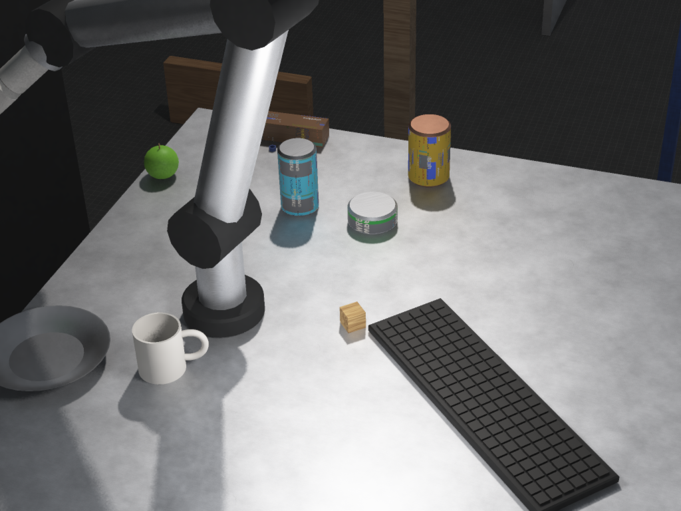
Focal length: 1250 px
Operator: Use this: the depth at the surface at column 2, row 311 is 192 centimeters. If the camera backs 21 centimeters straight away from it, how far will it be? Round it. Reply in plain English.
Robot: That would be 213 centimeters.
